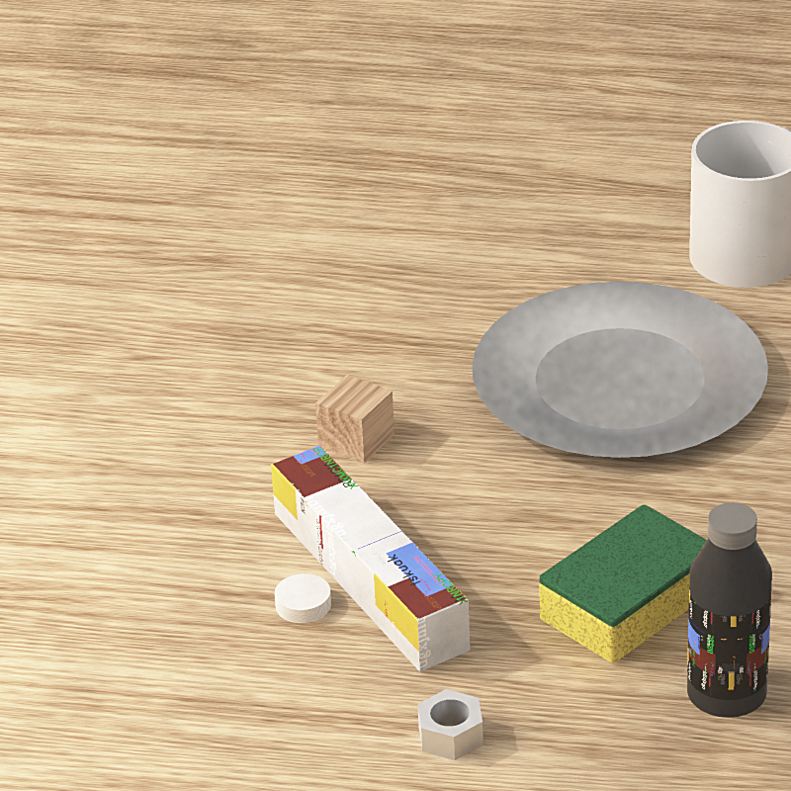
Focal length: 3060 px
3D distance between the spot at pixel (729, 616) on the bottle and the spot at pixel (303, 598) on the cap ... 30 cm
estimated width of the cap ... 4 cm
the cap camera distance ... 202 cm
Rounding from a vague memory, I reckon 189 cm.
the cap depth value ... 202 cm
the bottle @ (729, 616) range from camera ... 190 cm
